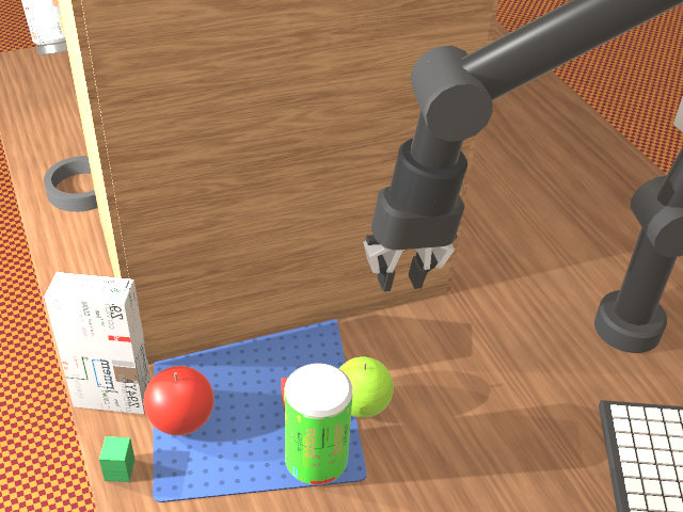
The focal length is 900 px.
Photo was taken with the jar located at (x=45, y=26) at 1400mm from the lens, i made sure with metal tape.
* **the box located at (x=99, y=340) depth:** 999mm
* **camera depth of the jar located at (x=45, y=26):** 1400mm
